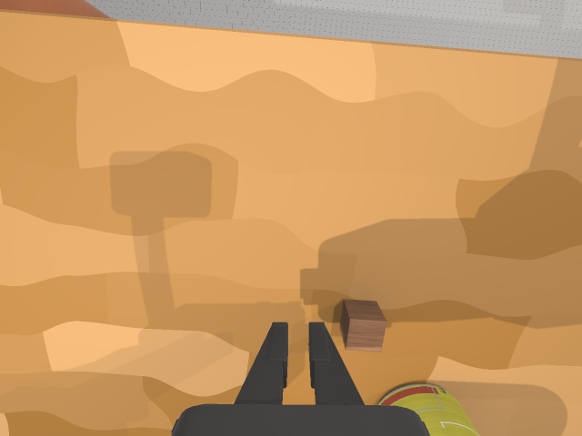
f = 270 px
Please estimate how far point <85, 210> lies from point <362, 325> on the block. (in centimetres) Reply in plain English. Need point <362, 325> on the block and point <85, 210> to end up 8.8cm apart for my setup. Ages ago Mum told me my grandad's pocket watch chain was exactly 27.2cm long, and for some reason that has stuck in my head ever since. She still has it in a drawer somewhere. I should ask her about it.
The distance from point <362, 325> on the block to point <85, 210> is 20.1cm.

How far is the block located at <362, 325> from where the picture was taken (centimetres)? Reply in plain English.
In camera coordinates, the block located at <362, 325> has a depth of 18.1cm.

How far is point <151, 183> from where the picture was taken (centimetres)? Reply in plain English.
Measured from the camera, point <151, 183> is 18.1cm away.

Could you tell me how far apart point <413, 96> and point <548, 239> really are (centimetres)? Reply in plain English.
The segment joining point <413, 96> and point <548, 239> has a length of 13.9cm.

